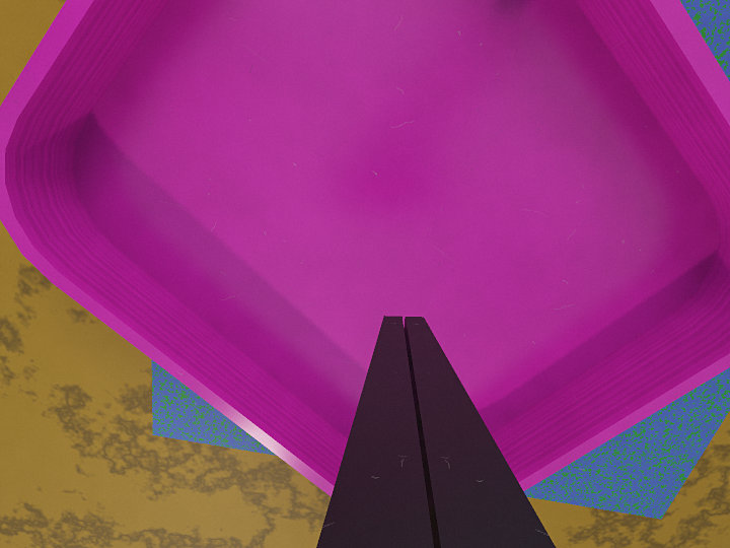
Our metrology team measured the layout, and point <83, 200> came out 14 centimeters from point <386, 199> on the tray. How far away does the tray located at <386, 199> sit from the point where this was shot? Around 18.3 centimeters.
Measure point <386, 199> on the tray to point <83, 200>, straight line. 14 centimeters.
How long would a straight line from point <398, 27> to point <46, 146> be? Around 14.8 centimeters.
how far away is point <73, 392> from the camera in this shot Around 23.2 centimeters.
